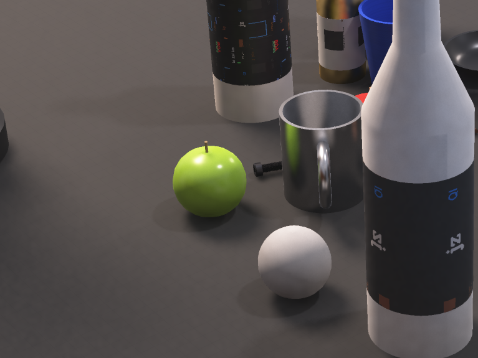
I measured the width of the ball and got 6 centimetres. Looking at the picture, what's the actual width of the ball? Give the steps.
Actual size ≈ 6.0 cm (from the question)
There's nothing to calculate: the width is 6.0 cm.
